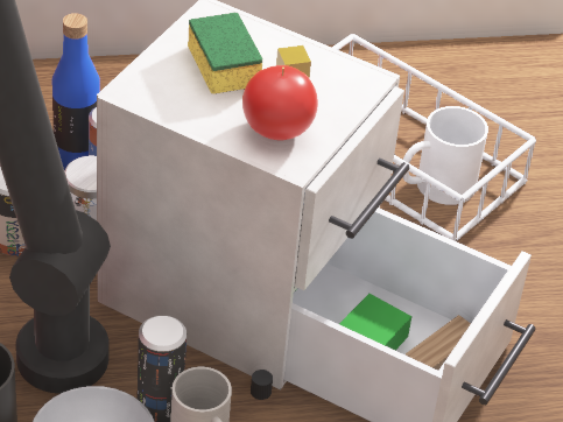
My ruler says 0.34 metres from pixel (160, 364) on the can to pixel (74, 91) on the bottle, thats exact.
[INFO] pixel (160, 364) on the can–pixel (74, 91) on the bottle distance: 0.34 metres.
